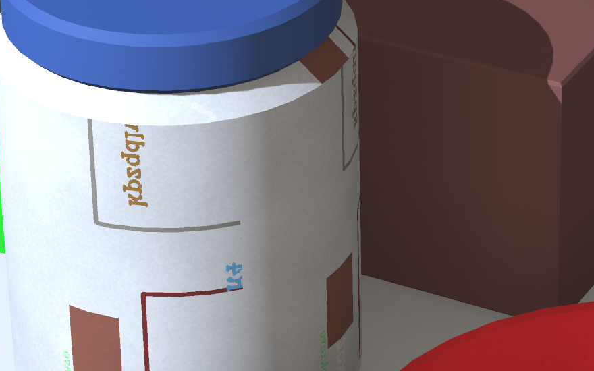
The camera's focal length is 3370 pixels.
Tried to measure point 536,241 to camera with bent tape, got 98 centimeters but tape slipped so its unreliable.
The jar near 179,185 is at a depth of 75 centimeters.
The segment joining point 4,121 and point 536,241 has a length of 14 centimeters.
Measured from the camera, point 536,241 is 83 centimeters away.
